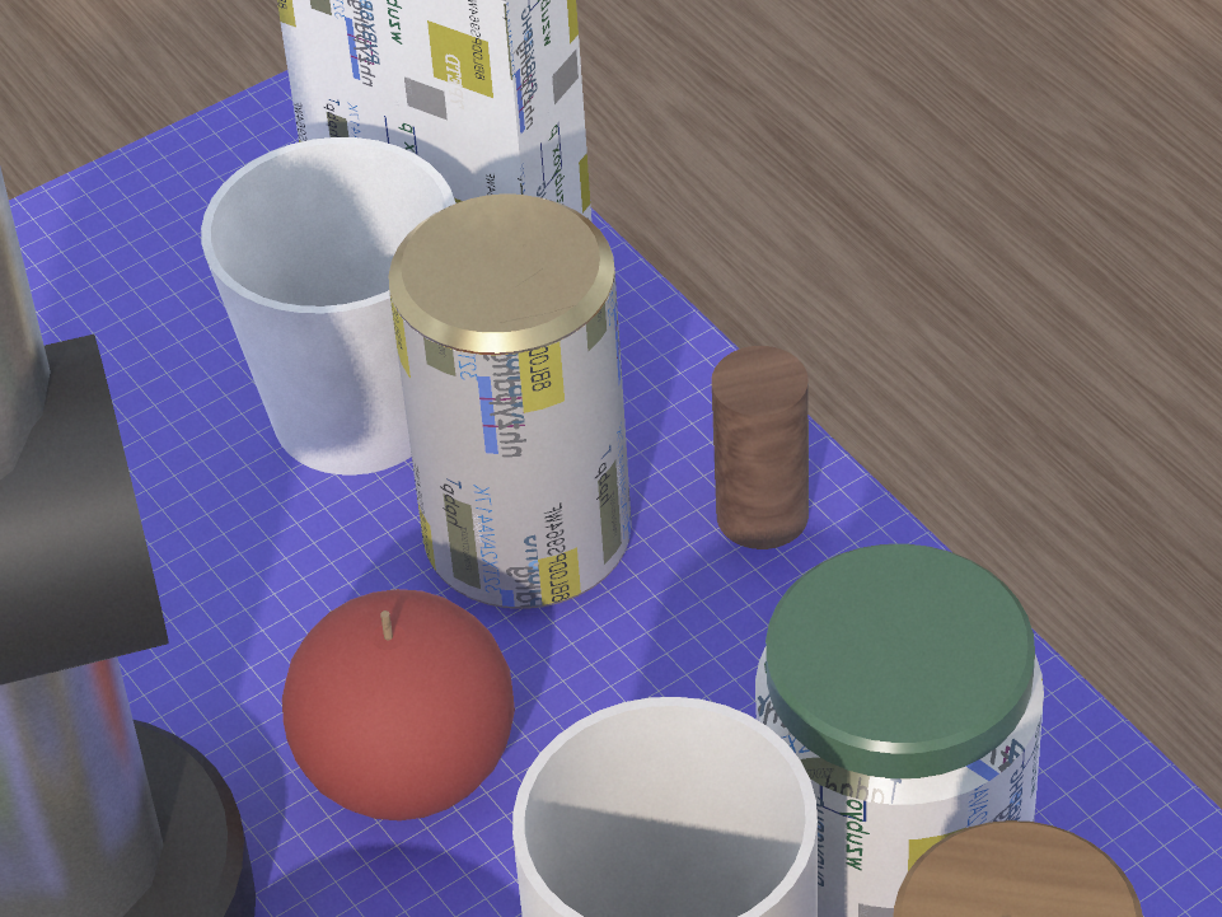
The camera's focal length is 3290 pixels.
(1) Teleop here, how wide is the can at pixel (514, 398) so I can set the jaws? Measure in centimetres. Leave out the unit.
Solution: 6.4
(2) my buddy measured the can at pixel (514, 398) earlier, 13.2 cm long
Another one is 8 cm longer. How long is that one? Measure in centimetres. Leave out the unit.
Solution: 21.2
